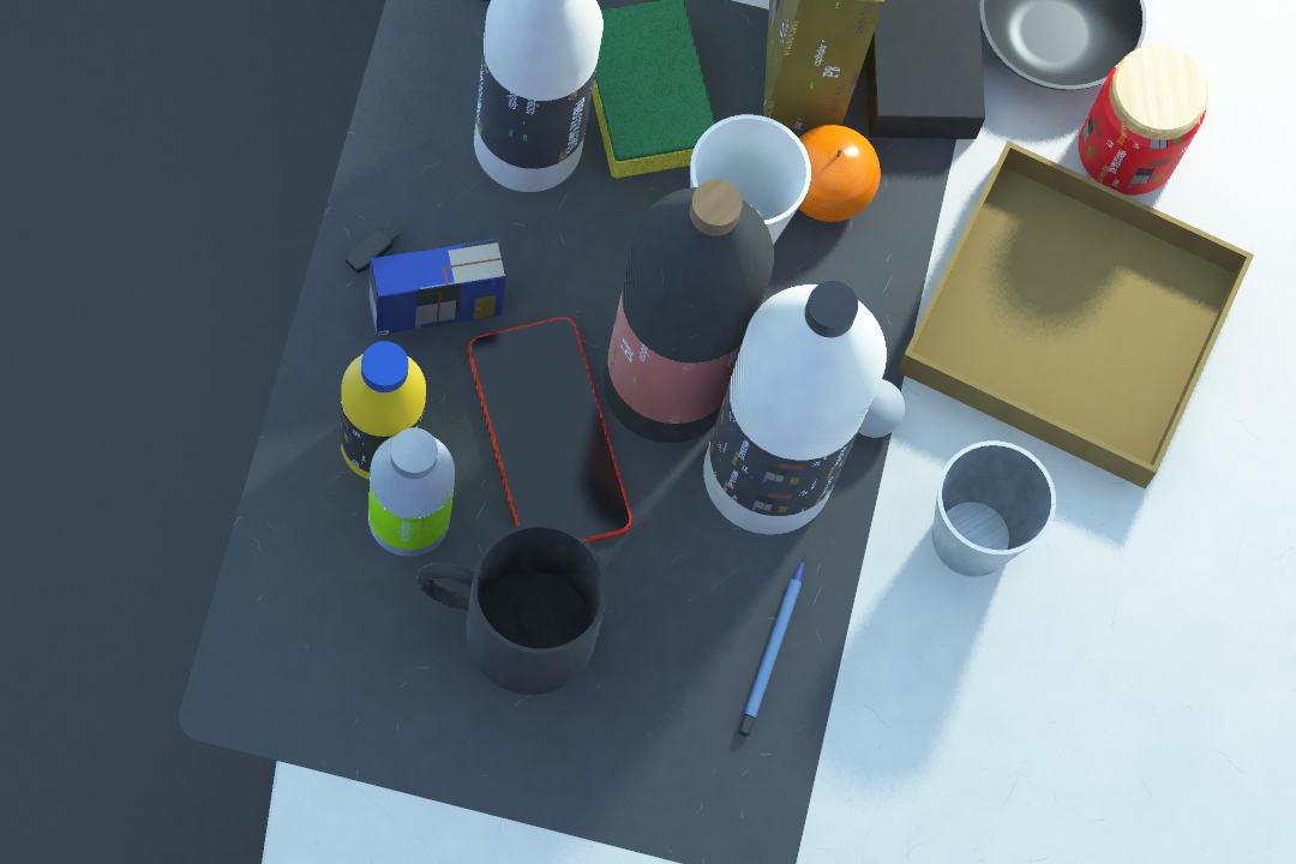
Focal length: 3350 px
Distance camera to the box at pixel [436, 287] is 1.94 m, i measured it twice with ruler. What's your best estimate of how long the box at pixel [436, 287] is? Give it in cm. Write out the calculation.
Distance from the camera ~ 194.0 cm (from the question)
Edge pixels: (368, 297), (505, 276)
Span in pixels = sqrt((505 - 368)**2 + (297 - 276)**2) = 139 px
Actual span = distance from the camera * span in pixels / focal length = 194.0 * 139 / 3350 = 8.0 cm
